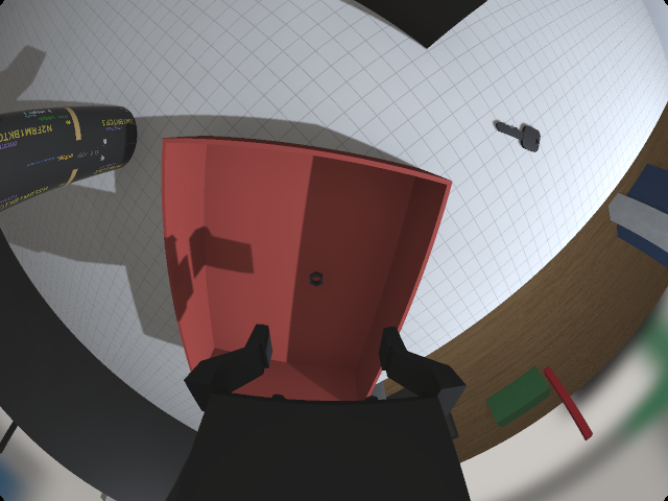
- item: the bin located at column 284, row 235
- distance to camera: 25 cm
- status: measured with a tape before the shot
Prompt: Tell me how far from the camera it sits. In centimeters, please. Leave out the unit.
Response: 25

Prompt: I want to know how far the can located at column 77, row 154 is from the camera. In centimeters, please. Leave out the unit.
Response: 12.6

